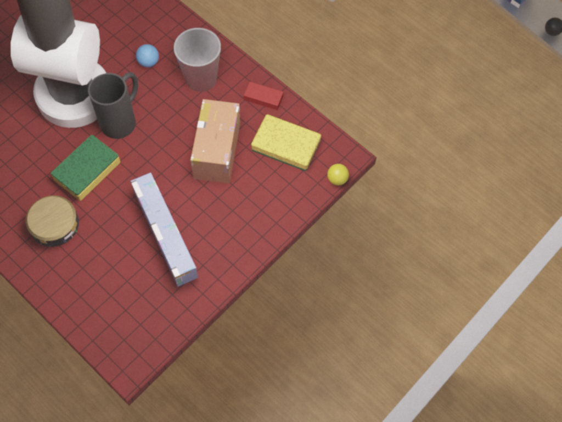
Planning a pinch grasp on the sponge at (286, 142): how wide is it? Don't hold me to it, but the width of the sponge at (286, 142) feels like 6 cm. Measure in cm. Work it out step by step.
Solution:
Distance: about 147.7 cm
Edge pixels: (278, 161), (293, 123)
Size in pixels = sqrt((293 - 278)^2 + (161 - 123)^2) = 41 px
Focal length: about 820 px
Actual size = distance * size in pixels / focal length = 147.7 * 41 / 820 = 7.4 cm
